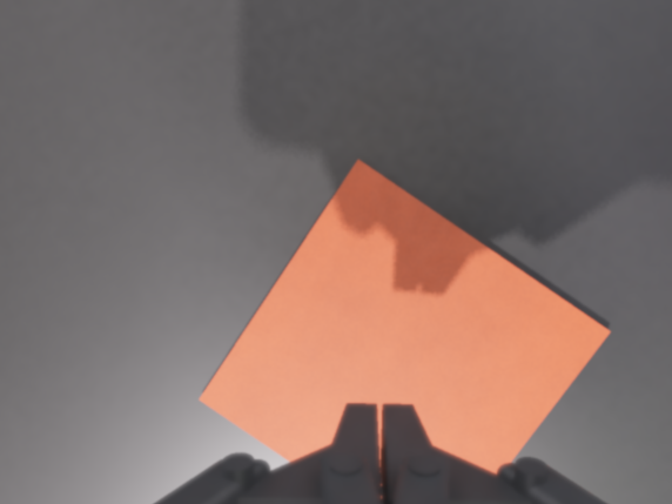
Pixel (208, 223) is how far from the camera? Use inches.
5.7 in
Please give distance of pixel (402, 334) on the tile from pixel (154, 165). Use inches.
2.9 in
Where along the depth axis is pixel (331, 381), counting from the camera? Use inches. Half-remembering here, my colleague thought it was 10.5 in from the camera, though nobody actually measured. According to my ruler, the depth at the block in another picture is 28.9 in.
5.6 in
